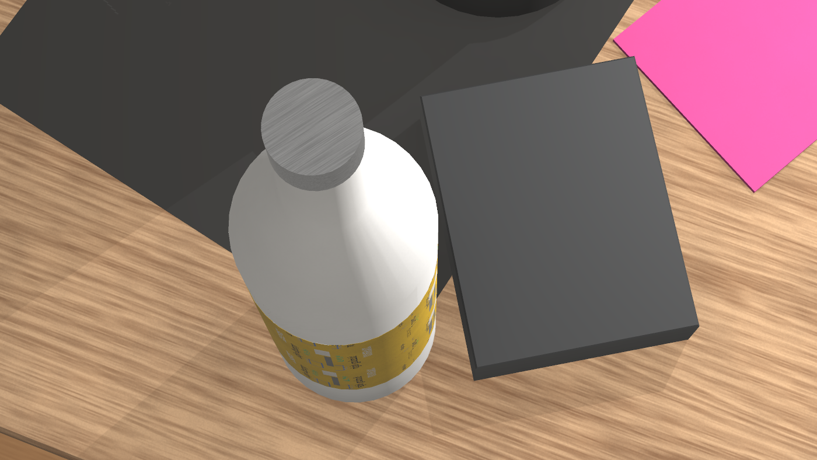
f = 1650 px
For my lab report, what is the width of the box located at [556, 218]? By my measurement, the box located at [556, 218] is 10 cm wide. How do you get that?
Real span: about 10.0 cm (from the question)
So the width is 10.0 cm.
